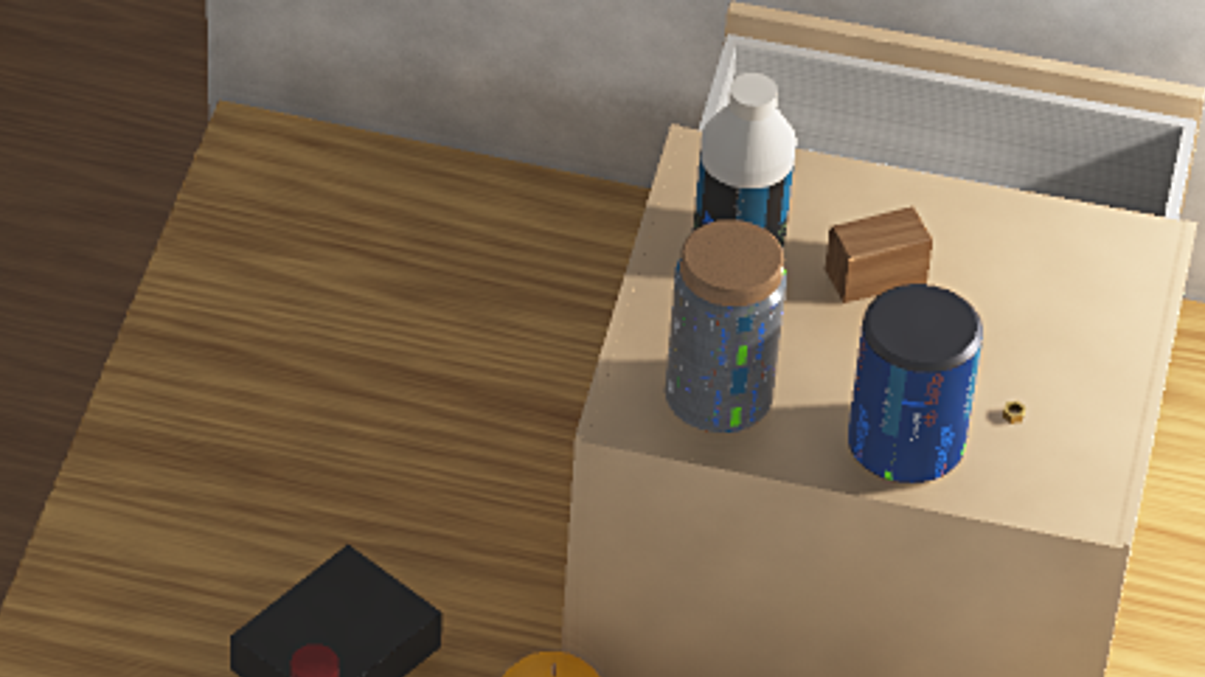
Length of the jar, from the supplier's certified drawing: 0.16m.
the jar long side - 0.16m.
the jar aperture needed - 0.08m.
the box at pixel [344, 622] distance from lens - 3.77m.
